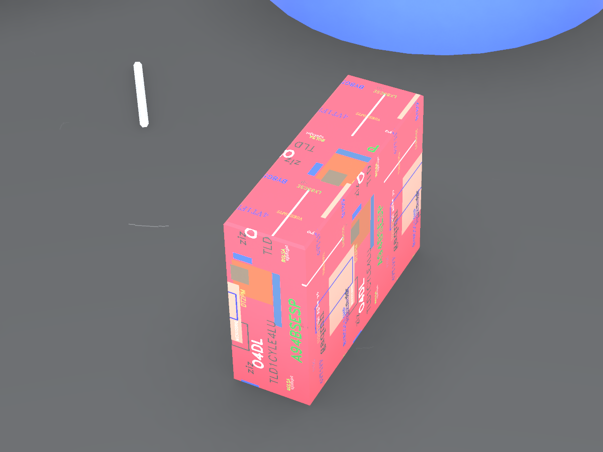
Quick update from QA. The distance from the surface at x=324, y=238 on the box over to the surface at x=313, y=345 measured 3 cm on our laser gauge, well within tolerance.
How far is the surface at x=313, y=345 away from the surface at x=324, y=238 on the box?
3 cm
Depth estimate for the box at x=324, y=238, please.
approx. 41.6 cm
